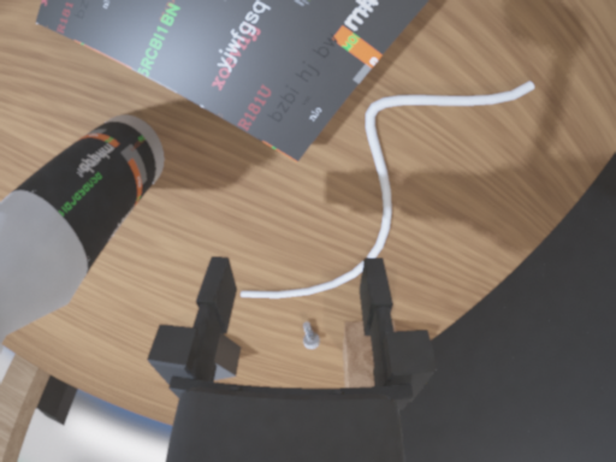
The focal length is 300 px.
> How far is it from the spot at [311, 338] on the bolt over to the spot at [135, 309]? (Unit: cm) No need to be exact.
23 cm
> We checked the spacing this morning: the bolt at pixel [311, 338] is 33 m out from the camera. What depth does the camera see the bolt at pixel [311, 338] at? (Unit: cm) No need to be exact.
It looks closer to 33 cm, so I'd double-check that 33 m.
